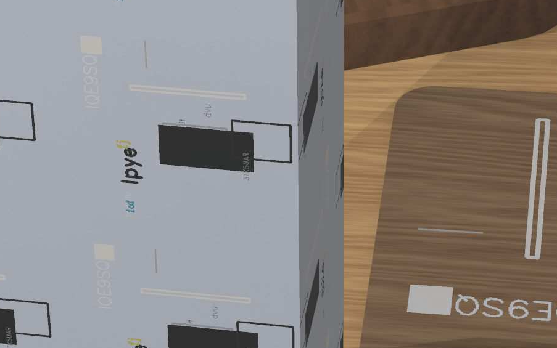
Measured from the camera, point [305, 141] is 66 cm away.
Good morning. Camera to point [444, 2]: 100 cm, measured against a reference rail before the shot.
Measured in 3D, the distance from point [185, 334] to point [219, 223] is 4 cm.
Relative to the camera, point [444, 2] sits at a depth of 100 cm.
